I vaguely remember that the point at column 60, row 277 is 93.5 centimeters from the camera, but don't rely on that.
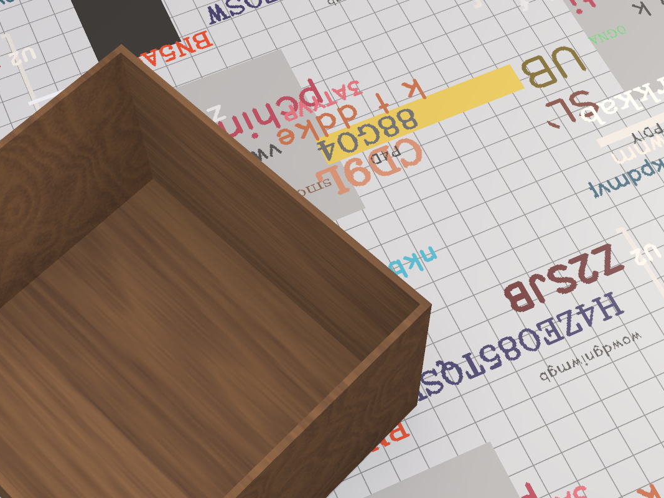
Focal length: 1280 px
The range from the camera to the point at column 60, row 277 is 46.2 centimeters.
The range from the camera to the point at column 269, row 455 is 34.8 centimeters.
